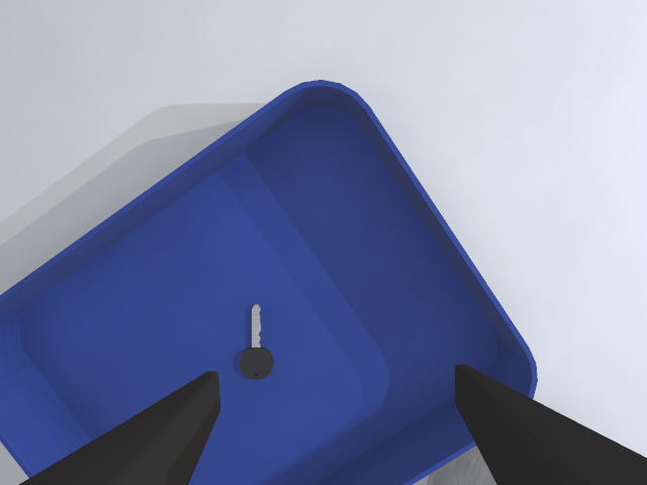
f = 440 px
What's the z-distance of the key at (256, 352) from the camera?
29.8 centimeters
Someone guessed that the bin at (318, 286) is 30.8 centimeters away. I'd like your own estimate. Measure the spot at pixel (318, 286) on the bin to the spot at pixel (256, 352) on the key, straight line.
6.2 centimeters
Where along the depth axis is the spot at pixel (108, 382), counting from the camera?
30.6 centimeters
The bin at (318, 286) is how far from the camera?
29.6 centimeters
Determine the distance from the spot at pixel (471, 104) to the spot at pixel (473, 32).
4.5 centimeters
